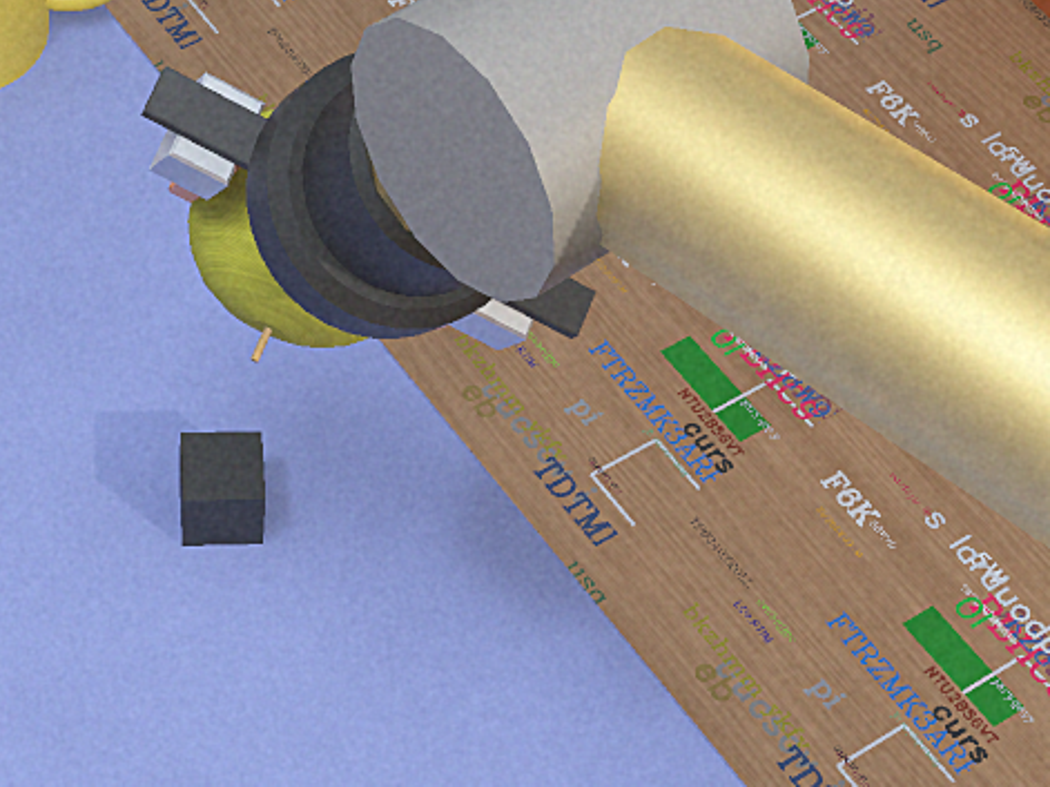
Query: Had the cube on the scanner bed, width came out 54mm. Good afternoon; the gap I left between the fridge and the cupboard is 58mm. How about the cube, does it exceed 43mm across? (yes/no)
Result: Yes
